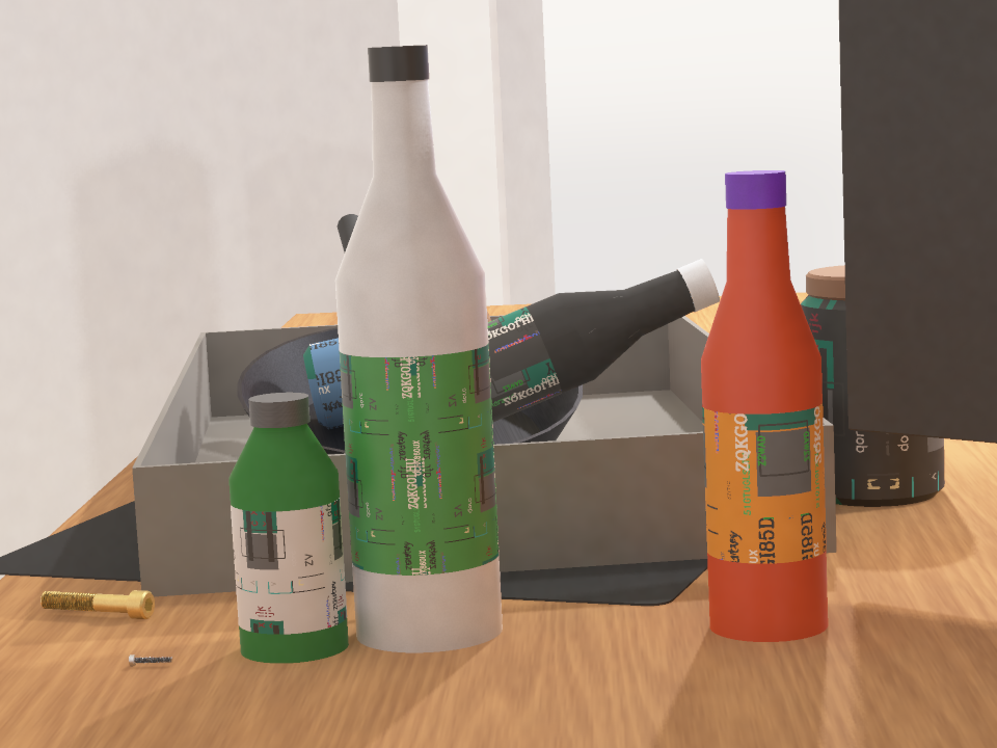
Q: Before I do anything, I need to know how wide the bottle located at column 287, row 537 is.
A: 5.4 centimetres
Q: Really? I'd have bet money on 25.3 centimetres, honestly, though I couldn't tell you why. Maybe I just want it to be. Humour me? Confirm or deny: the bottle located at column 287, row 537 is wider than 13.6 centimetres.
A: no
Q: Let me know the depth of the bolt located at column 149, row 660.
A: 105.9 centimetres
